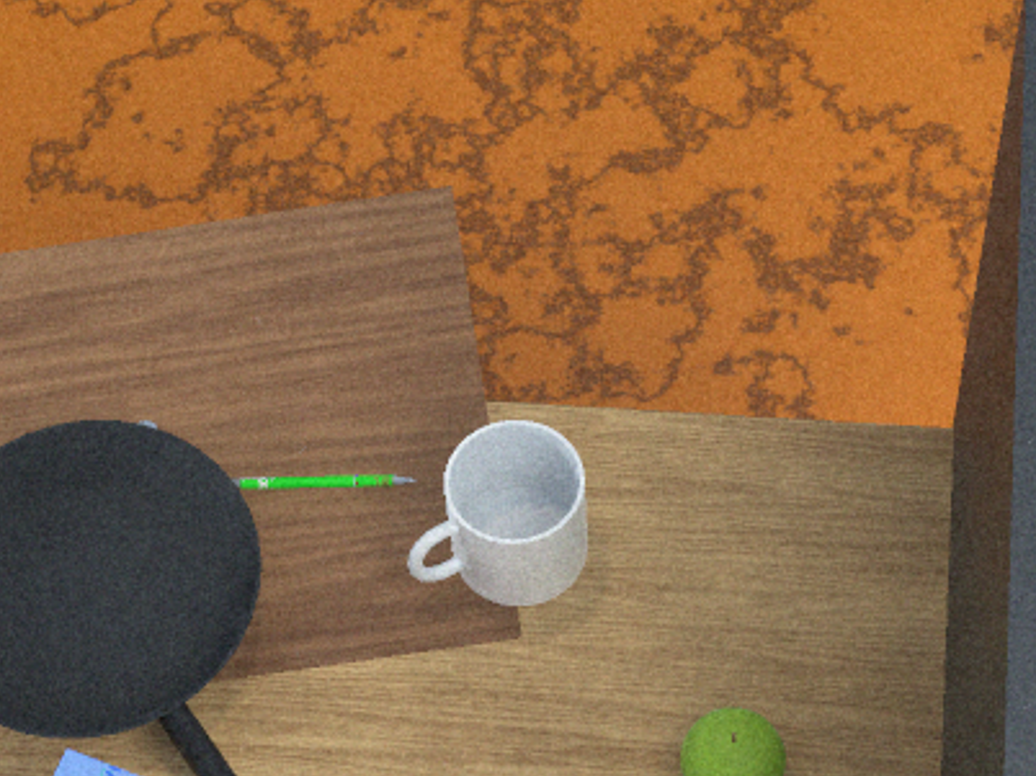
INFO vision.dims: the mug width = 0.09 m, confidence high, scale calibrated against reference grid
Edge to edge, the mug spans 0.09 m.
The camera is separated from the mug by 1.9 m.
